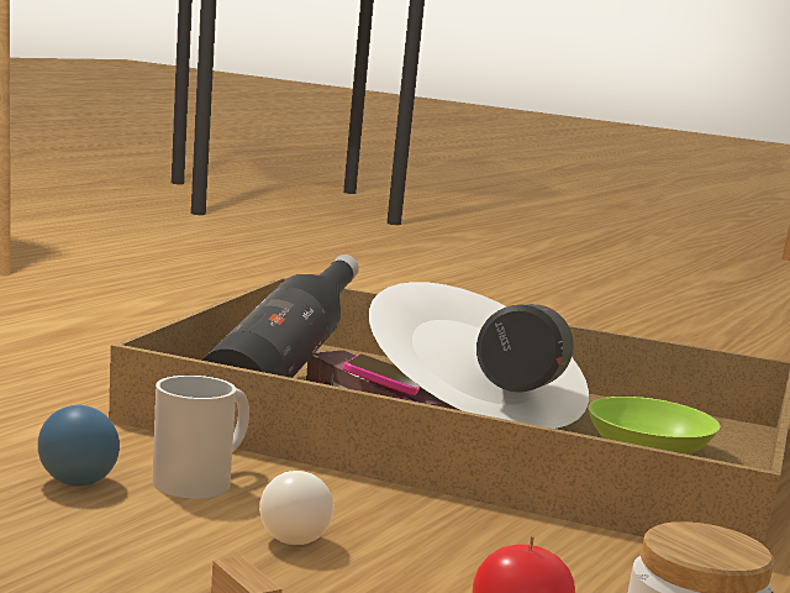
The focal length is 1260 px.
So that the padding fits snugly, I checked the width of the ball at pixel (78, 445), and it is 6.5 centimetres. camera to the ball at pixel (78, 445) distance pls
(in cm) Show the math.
Actual span = 6.5 cm (given)
Edges: (37, 445), (119, 445)
Span in pixels = 119 − 37 = 82 px
Depth = focal length × actual span / span in pixels = 1260 × 6.5 / 82 = 99.9 cm
